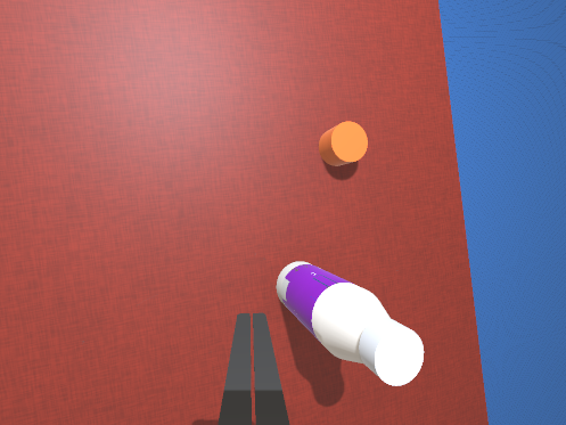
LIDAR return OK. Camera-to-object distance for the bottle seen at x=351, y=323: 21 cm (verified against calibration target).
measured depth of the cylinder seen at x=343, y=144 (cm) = 32.8
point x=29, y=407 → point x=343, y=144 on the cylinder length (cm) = 43.3
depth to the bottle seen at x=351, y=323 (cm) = 21
